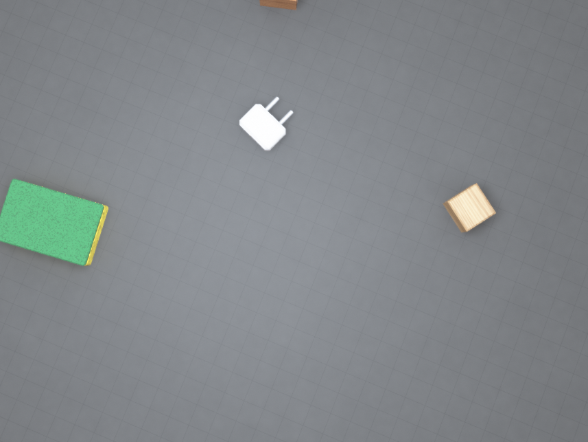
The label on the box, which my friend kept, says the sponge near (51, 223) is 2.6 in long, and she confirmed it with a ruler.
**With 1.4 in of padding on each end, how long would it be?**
Going by the figure you gave, it's 5.4 in.

